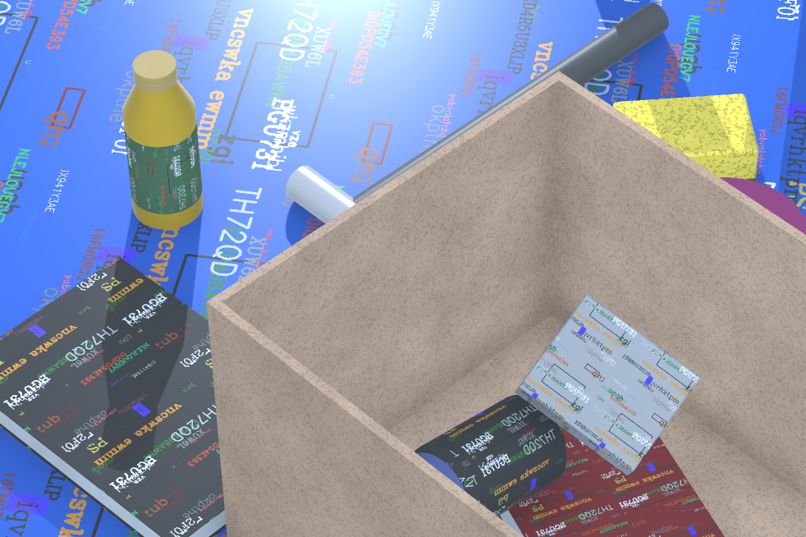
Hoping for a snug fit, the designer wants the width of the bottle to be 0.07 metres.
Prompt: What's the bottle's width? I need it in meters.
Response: approximately 0.05 metres

